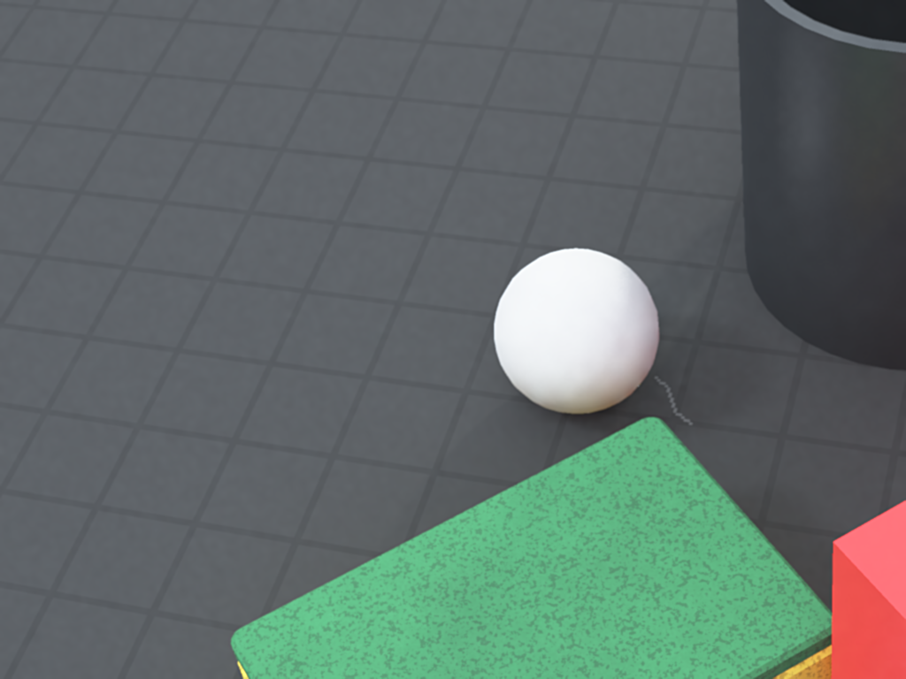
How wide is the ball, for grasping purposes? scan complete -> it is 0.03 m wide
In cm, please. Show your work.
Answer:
Actual size: about 3.0 cm (given)
Answer: 3.0 cm
